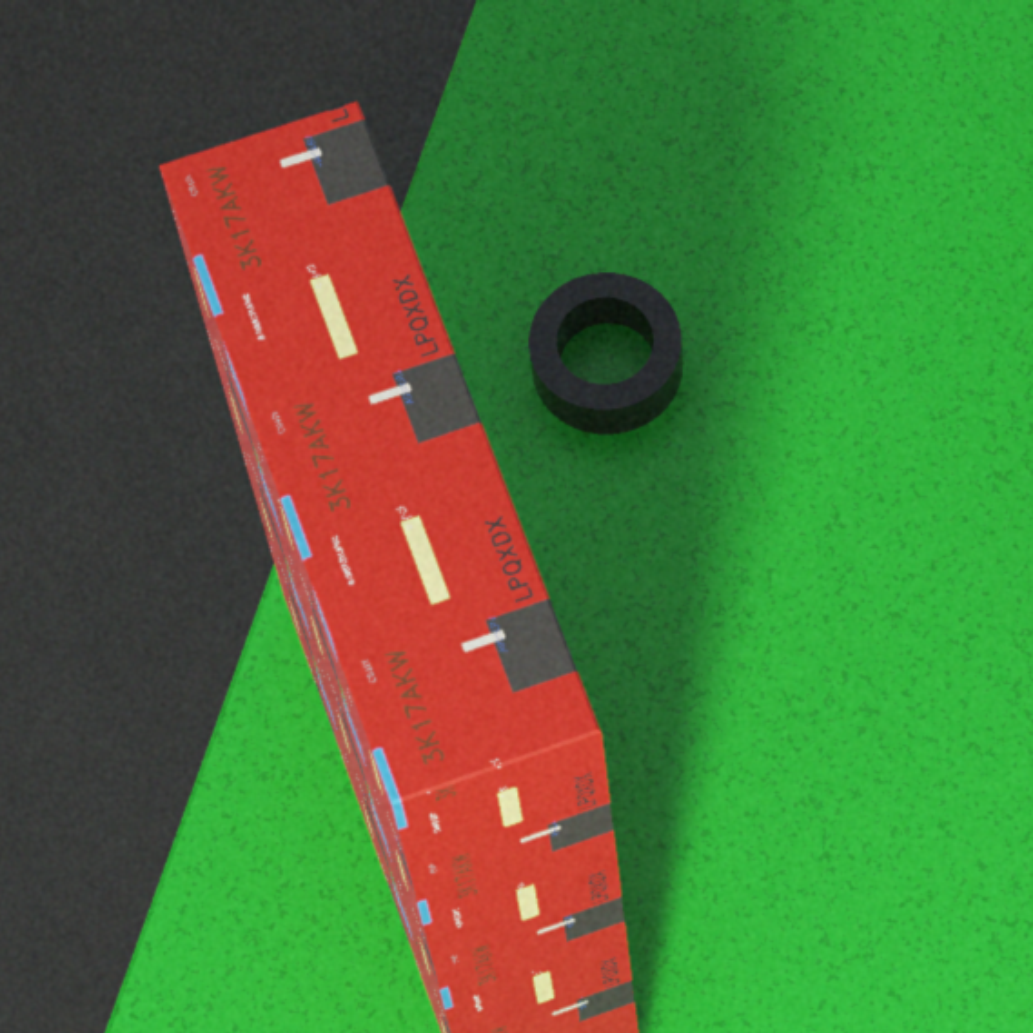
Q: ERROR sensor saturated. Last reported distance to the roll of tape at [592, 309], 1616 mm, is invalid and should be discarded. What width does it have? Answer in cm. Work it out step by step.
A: Distance ≈ 138.2 cm
Edges: (531, 353), (681, 353)
Size in pixels = 681 − 531 = 150 px
Focal length ≈ 4210 px
Actual size = distance × size in pixels / focal length = 138.2 × 150 / 4210 = 4.9 cm
